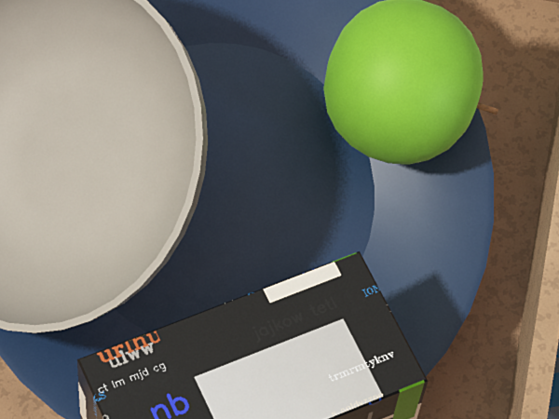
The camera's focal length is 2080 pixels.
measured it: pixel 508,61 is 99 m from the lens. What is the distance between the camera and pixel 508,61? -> Roughly 99 centimetres. The 99 m figure must have the wrong number or unit.
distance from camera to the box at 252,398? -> Roughly 79.6 centimetres.
